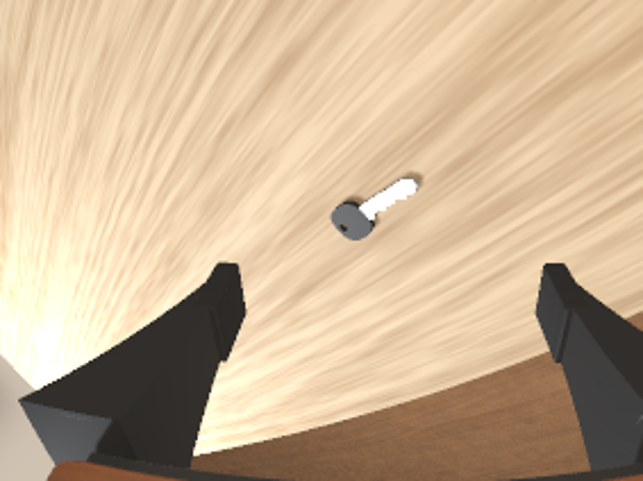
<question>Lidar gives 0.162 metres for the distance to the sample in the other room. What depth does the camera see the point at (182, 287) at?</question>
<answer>0.341 metres</answer>
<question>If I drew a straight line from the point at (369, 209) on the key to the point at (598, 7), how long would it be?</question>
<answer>0.124 metres</answer>
